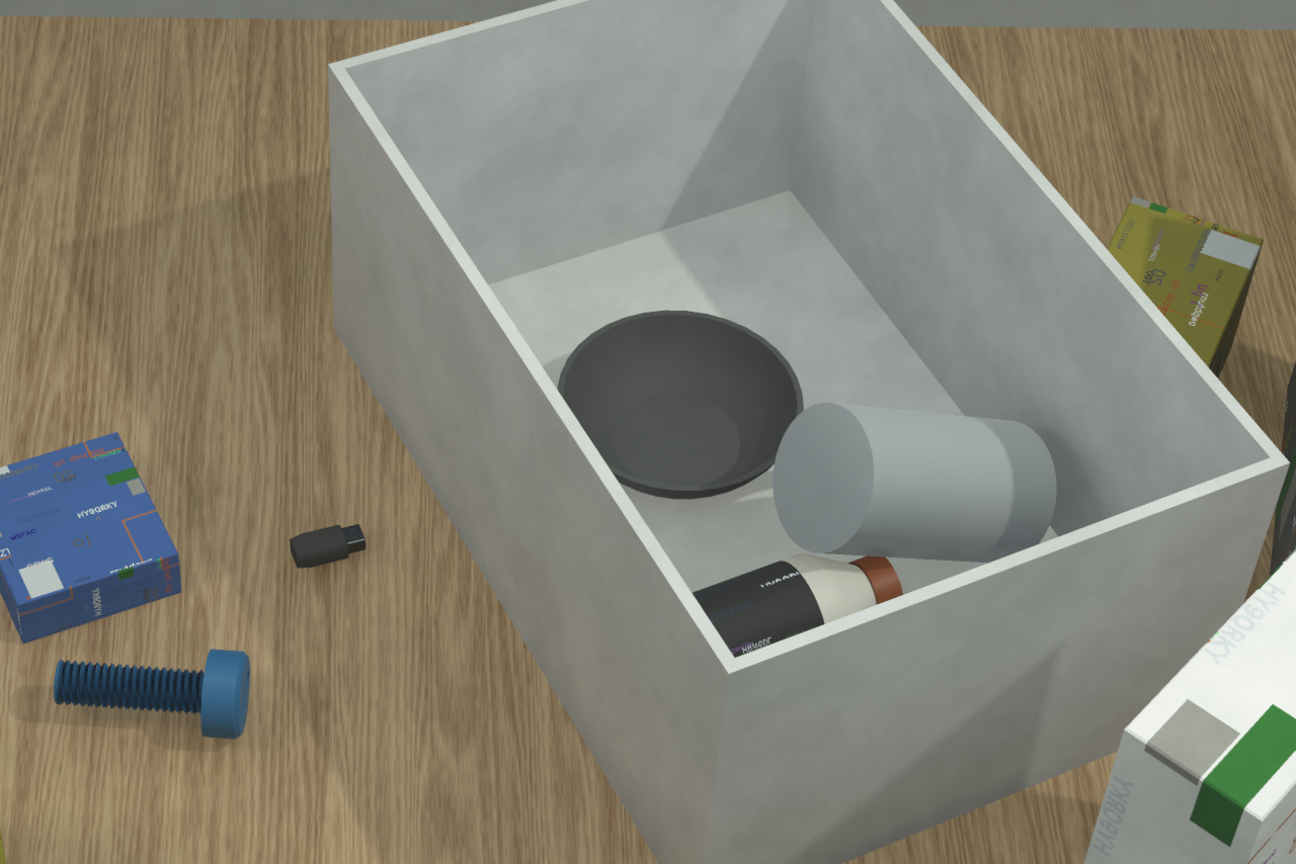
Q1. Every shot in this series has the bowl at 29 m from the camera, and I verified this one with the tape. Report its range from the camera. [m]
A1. Roughly 1.43 m. The 29 m figure must have the wrong number or unit.

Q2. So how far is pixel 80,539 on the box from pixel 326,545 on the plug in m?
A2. 0.11 m.

